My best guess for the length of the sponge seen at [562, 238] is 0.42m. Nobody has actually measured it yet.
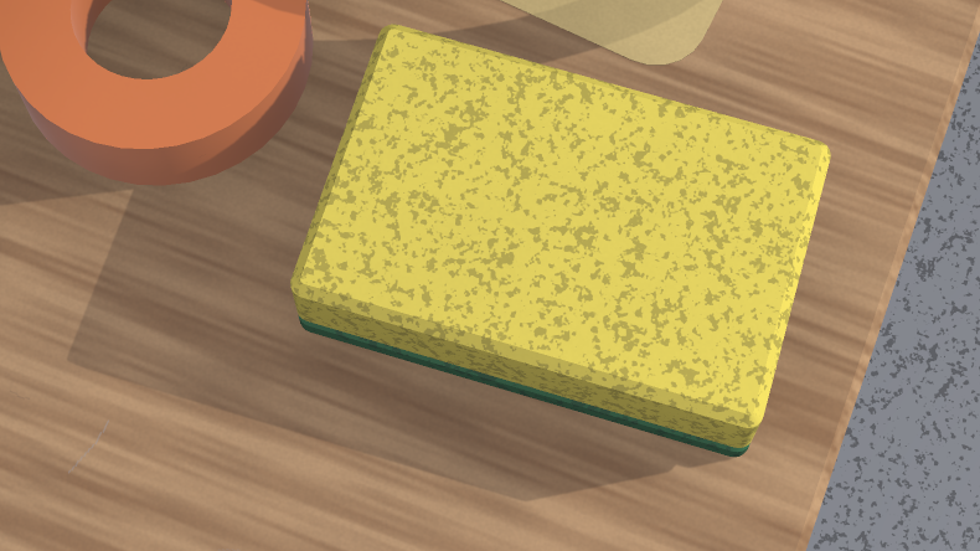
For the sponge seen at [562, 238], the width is 0.06m.
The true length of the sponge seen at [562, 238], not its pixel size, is 0.09m.
